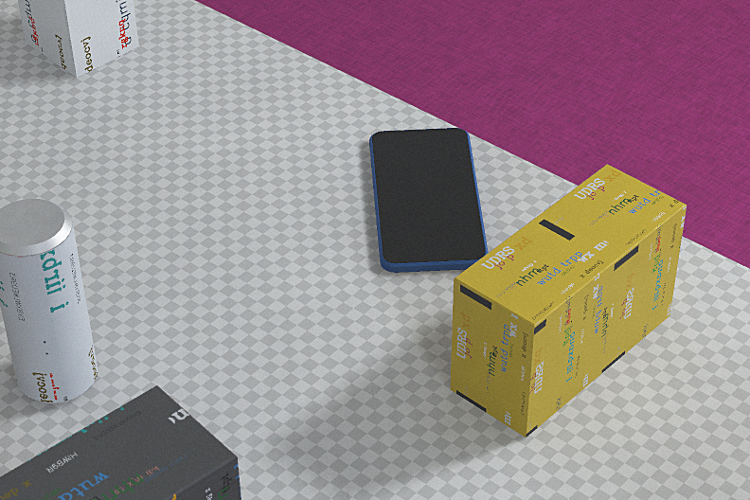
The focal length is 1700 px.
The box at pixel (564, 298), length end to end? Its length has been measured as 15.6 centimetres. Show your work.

Real span ≈ 15.6 cm (as stated)
No estimate is needed, so the answer is 15.6 cm.
